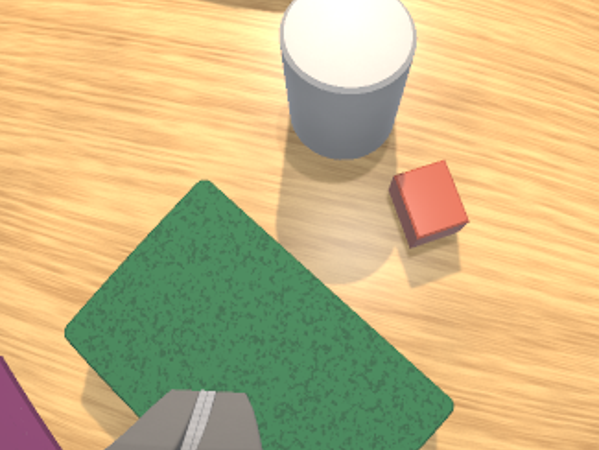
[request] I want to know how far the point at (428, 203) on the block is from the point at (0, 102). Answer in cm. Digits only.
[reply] 19.2
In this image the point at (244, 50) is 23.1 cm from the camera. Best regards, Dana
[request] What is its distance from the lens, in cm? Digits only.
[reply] 23.1
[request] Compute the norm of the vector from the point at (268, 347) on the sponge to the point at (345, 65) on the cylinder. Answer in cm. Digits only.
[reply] 8.9
